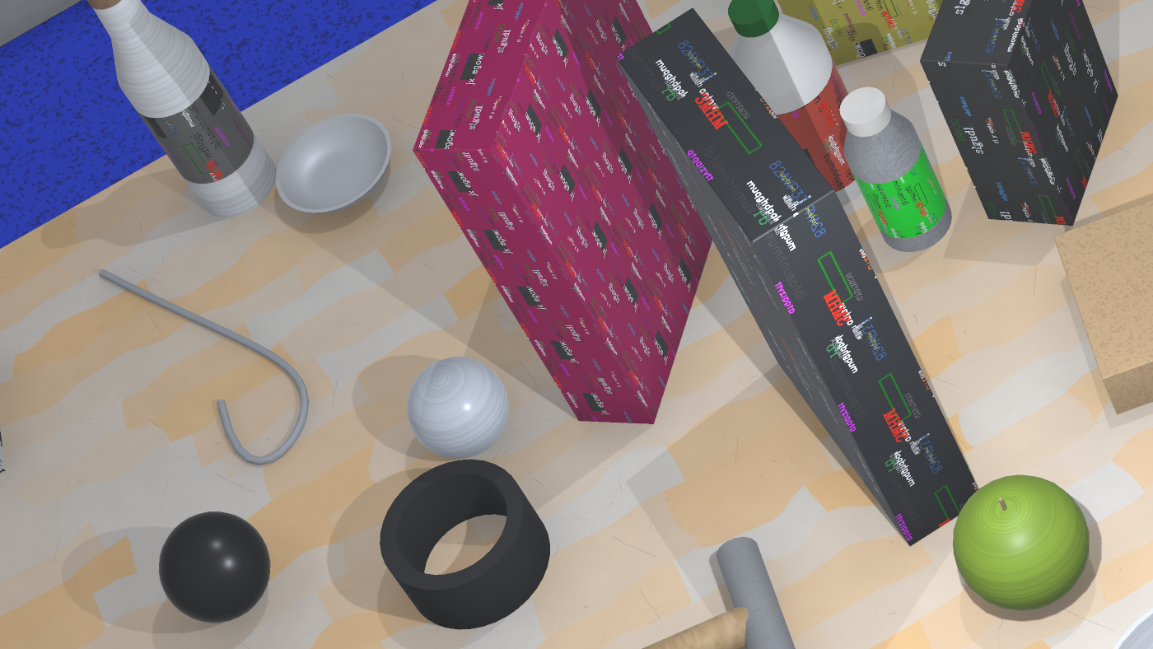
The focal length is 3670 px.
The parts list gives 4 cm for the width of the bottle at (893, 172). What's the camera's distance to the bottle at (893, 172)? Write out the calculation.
True size ≈ 4.0 cm (from the question)
Edges: (858, 184), (925, 153)
Size in pixels = sqrt((925 - 858)^2 + (184 - 153)^2) = 74 px
Depth = focal length * true size / size in pixels = 3670 * 4.0 / 74 = 198.4 cm
